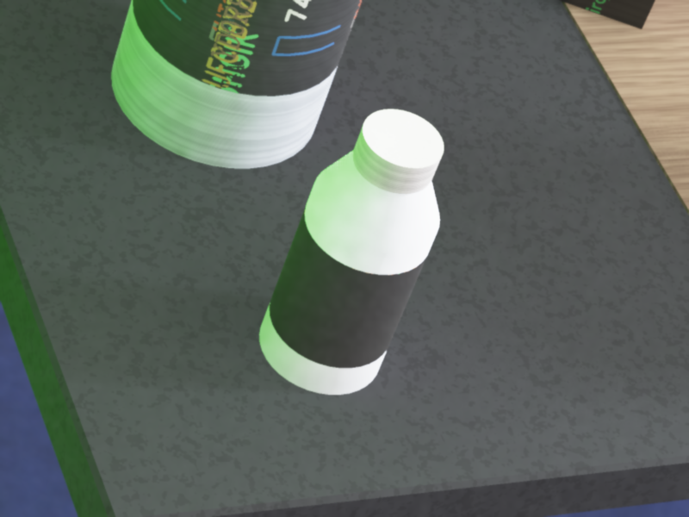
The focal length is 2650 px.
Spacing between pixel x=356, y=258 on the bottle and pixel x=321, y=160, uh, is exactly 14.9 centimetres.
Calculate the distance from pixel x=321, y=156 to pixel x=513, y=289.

about 9.8 centimetres

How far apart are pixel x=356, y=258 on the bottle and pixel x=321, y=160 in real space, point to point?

14.9 centimetres

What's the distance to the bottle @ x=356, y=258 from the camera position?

about 95.3 centimetres

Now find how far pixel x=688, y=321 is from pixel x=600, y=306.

about 3.8 centimetres

